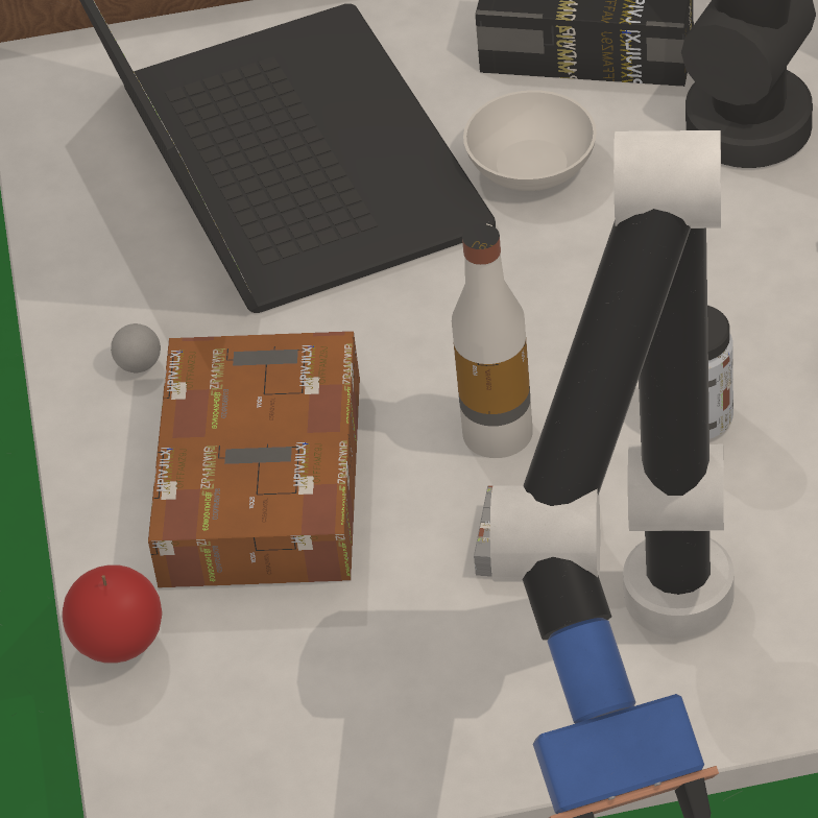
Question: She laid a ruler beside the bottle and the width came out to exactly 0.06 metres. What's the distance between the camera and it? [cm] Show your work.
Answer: Real size = 6.0 cm (given)
Edges: (454, 343), (525, 337)
Size in pixels = sqrt((525 - 454)**2 + (343 - 337)**2) = 71 px
Focal length ~ 3130 px
Distance from the camera = focal length * real size / size in pixels = 3130 * 6.0 / 71 = 264.5 cm
